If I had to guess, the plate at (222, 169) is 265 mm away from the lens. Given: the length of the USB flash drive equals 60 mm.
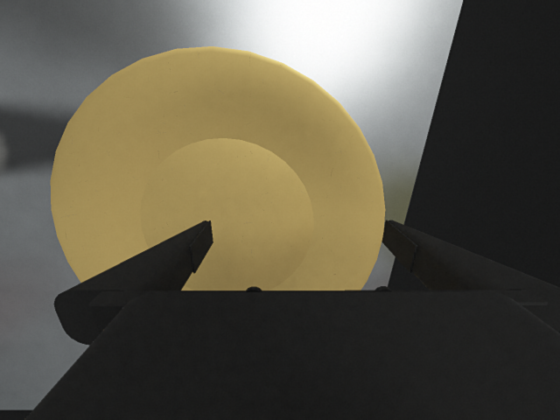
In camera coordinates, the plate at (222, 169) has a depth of 188 mm.
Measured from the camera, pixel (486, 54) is 978 mm away.
